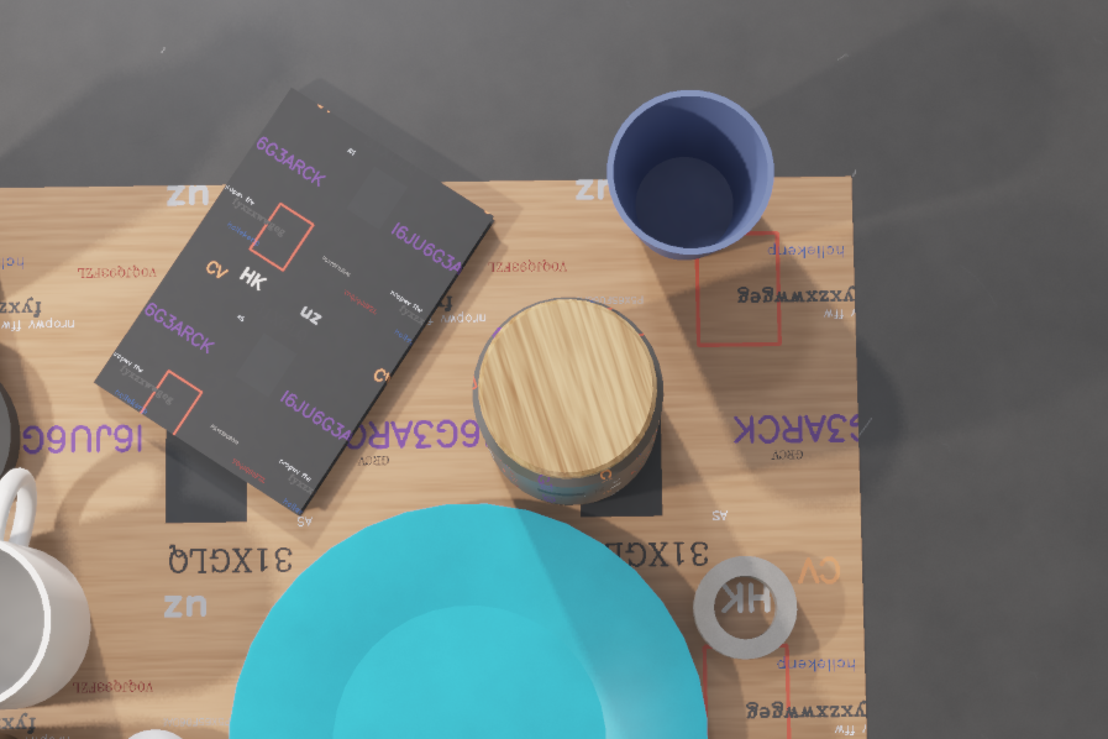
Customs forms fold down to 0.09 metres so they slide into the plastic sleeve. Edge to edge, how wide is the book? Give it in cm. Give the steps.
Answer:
Distance from the camera ≈ 143.2 cm
Opposite edges: (194, 234), (397, 367)
Span in the image = √((397 - 194)² + (367 - 234)²) = 243 px
Focal length ≈ 2790 px
True span = distance from the camera · span in the image / focal length = 143.2 · 243 / 2790 = 12.5 cm
